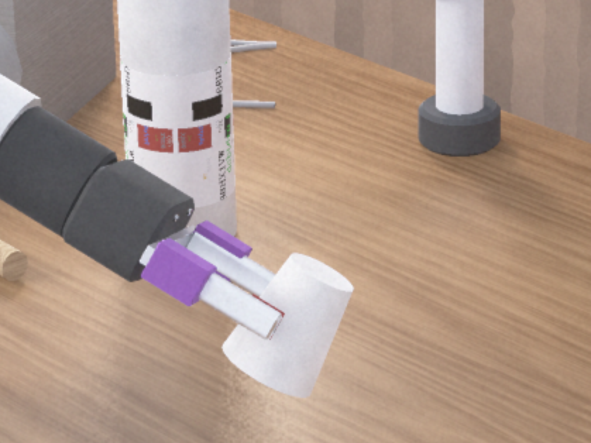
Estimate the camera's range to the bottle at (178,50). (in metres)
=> 2.13
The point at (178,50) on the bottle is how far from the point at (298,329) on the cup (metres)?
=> 0.41
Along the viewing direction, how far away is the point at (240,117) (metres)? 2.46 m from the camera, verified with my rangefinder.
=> 2.46
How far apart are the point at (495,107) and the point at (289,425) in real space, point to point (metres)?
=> 0.52
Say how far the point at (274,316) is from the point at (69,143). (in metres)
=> 0.18
